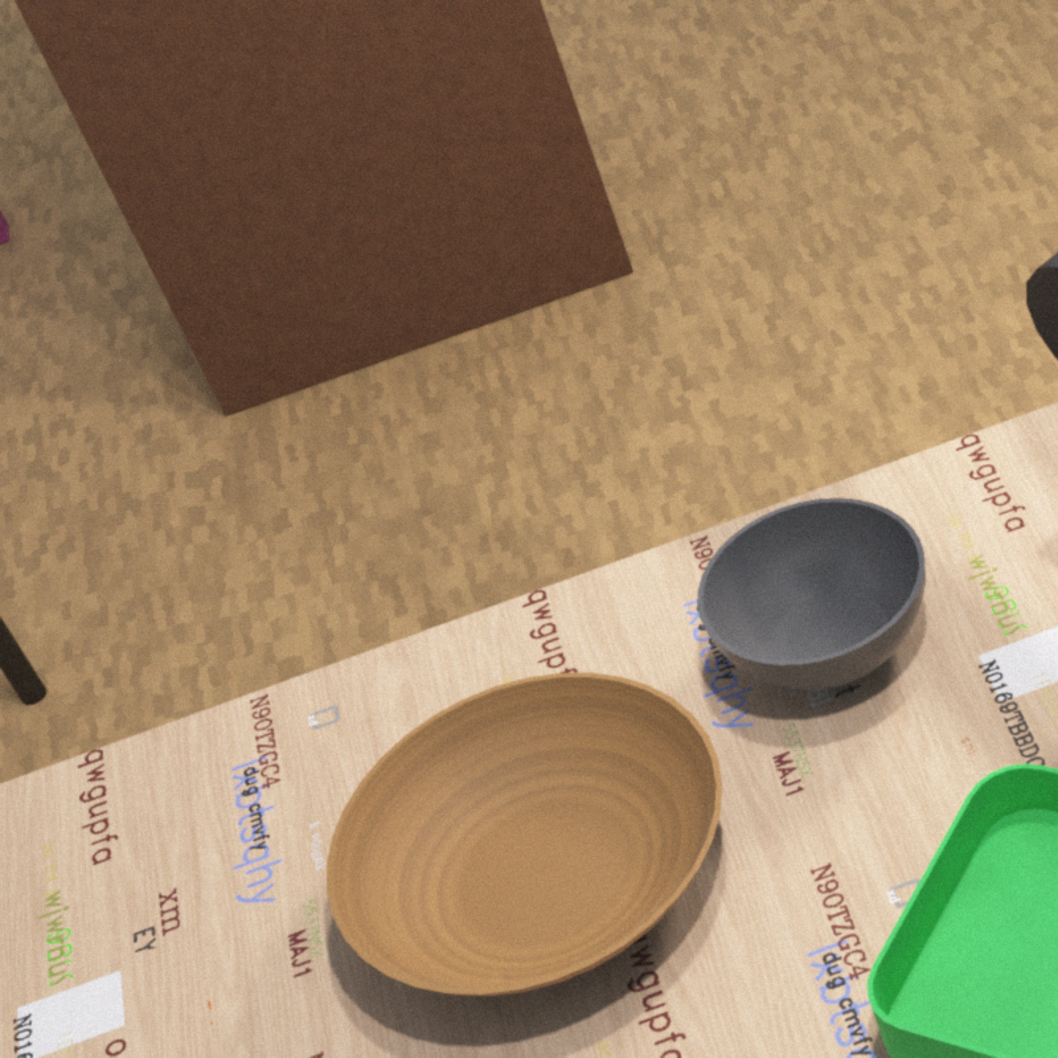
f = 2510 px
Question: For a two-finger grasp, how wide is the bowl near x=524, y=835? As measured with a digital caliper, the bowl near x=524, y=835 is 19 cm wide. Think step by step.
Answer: Real size = 19.0 cm (your figure)
There's nothing to calculate: the width is 19.0 cm.
